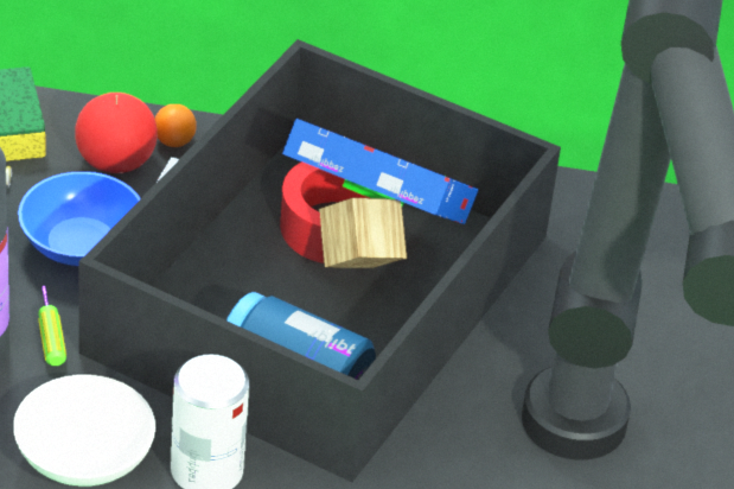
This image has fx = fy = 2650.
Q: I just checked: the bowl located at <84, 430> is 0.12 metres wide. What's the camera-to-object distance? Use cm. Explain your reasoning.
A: Physical span = 12.0 cm (your figure)
Edge pixels: (14, 430), (154, 430)
Apparent span = 154 - 14 = 140 px
Depth = focal length × physical span / apparent span = 2650 × 12.0 / 140 = 227.1 cm
